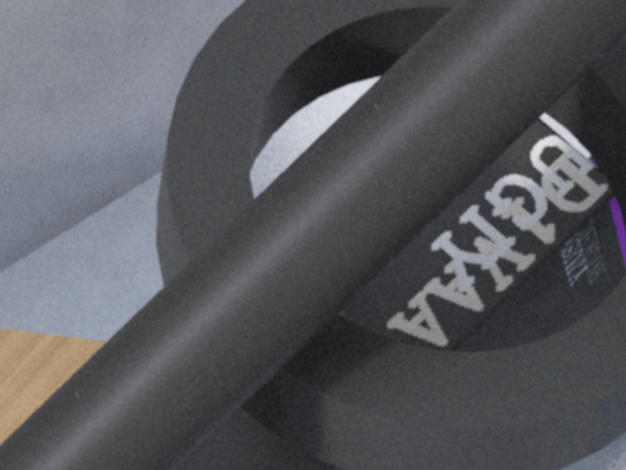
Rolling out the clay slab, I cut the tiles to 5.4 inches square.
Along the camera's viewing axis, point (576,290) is 33.2 inches out.
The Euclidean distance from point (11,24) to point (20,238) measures 3.4 inches.
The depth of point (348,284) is 29.4 inches.
